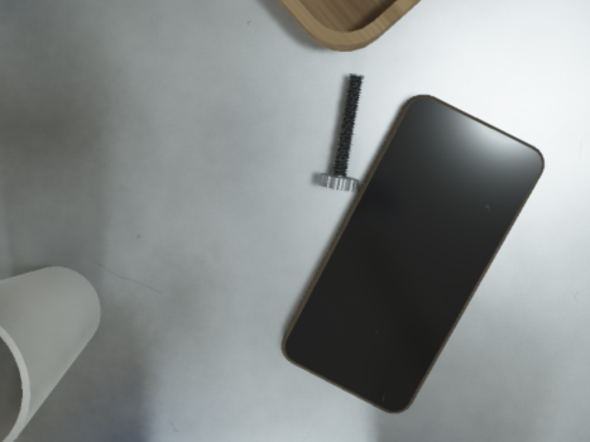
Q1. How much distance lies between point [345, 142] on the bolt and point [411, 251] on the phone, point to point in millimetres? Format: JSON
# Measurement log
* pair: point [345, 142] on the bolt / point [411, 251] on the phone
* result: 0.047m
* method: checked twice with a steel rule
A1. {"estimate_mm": 47}

